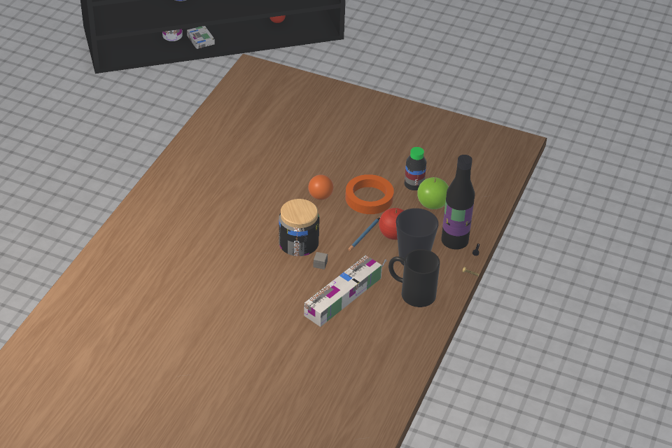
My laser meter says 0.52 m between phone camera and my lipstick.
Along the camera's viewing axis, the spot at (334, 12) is 4.84 m out.
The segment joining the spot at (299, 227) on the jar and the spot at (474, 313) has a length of 1.19 m.
